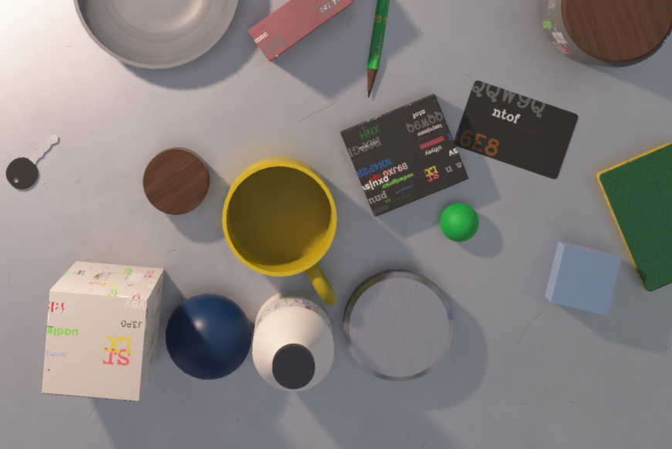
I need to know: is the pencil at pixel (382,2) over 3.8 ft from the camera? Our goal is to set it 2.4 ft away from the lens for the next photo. yes
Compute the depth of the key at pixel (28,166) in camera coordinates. It's about 6.4 ft away.
